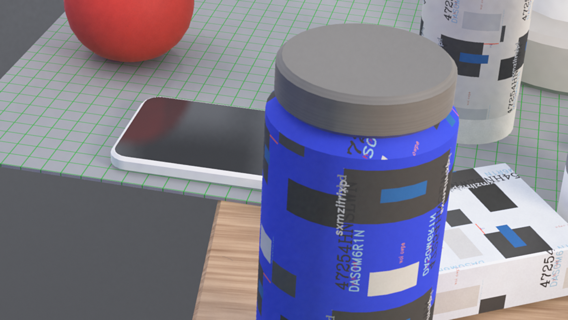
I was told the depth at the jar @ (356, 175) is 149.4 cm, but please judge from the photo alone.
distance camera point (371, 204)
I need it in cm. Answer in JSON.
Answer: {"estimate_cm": 39.3}
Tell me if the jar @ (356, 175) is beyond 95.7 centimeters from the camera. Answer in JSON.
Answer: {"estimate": false}
